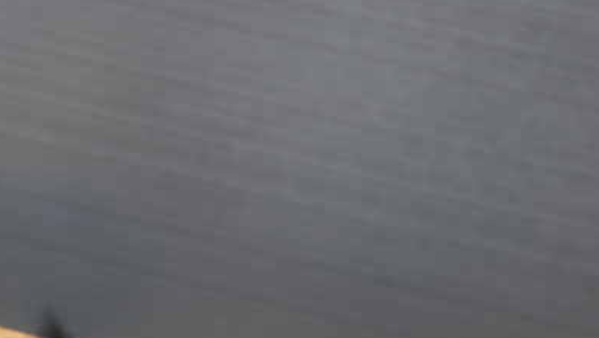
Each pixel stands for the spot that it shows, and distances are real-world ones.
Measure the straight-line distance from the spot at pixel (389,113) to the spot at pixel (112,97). 0.08 meters
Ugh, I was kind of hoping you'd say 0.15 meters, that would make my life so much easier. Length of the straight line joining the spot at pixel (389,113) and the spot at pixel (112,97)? 0.08 meters
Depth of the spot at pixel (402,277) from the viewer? 1.27 meters
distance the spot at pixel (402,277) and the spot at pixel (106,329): 0.1 meters
